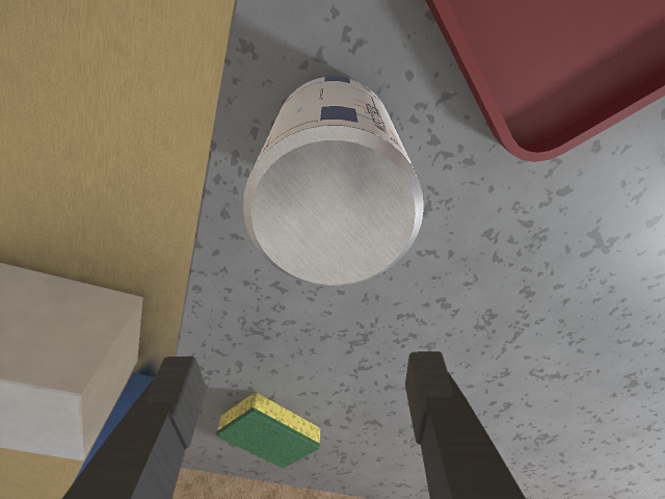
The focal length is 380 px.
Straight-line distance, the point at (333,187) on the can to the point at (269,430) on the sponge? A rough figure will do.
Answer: approx. 0.33 m
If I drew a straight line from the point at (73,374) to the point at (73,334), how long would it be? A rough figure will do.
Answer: approx. 0.12 m
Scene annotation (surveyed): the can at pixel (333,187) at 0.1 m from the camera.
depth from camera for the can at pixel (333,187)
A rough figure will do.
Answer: 0.1 m
